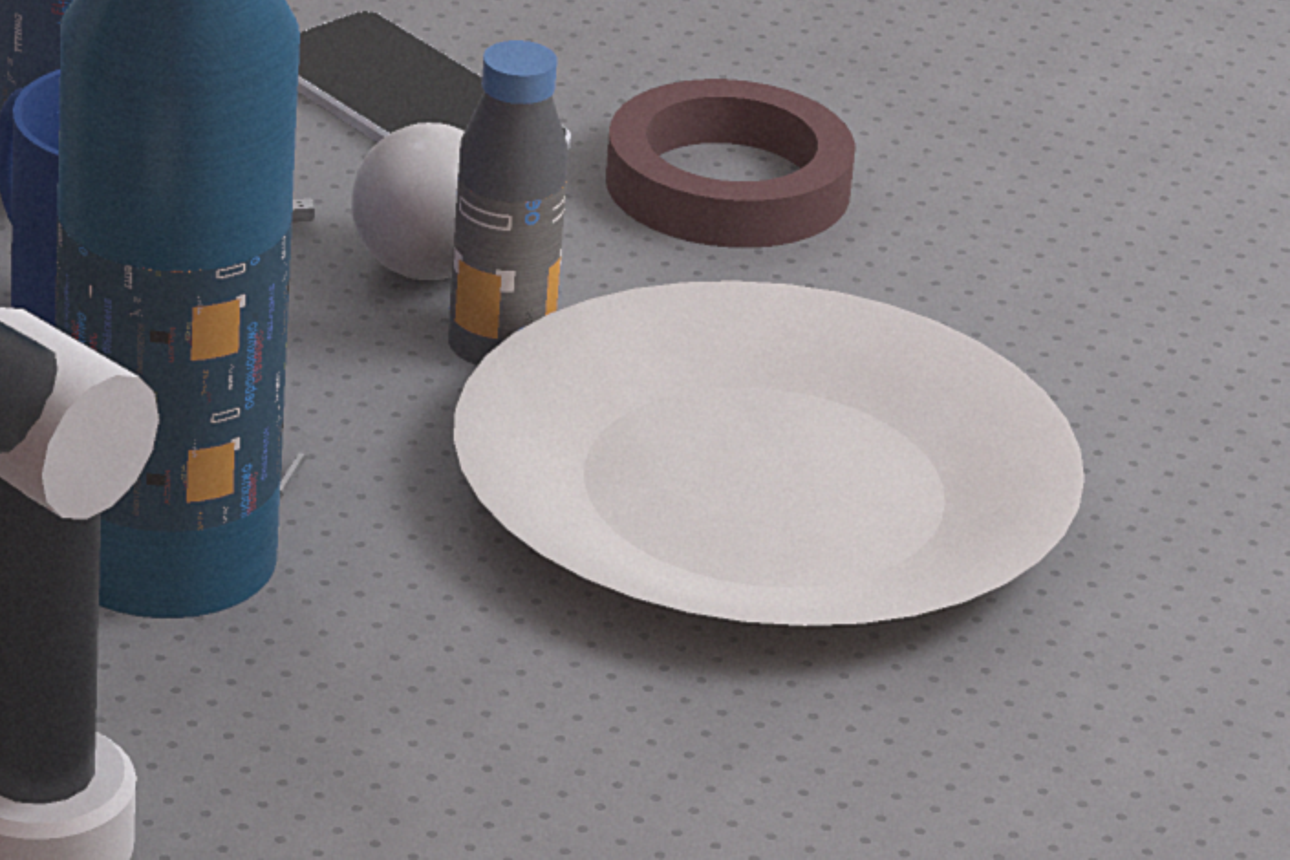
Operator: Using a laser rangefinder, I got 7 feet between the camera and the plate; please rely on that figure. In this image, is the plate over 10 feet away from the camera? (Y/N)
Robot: N.
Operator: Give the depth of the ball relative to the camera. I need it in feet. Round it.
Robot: 7
